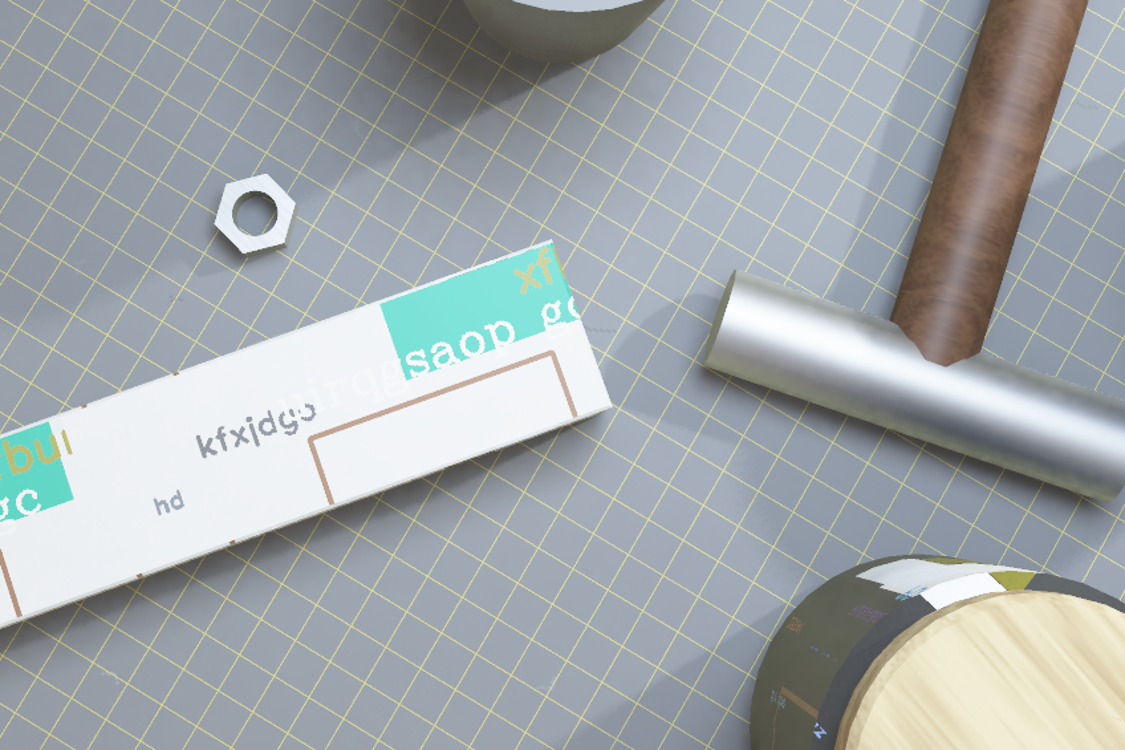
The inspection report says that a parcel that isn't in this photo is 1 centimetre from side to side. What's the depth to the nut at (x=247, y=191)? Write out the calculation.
True span ≈ 2.3 cm
Edges: (226, 184), (287, 245)
Span in the image = √((287 - 226)² + (245 - 184)²) = 86 px
Focal length ≈ 1960 px
Distance from the camera = focal length · true span / span in the image = 1960 · 2.3 / 86 = 52.4 cm
